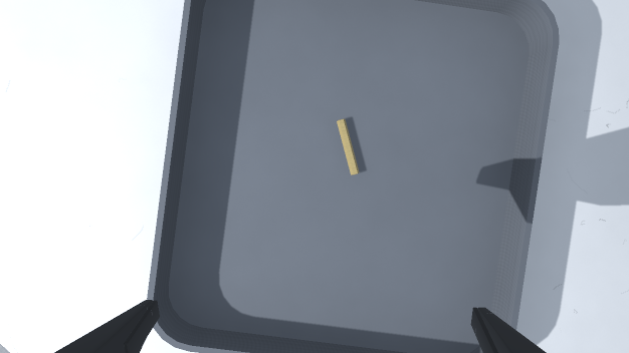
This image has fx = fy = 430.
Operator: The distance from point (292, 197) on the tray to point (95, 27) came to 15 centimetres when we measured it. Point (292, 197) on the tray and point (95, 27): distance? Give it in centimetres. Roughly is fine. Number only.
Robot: 15
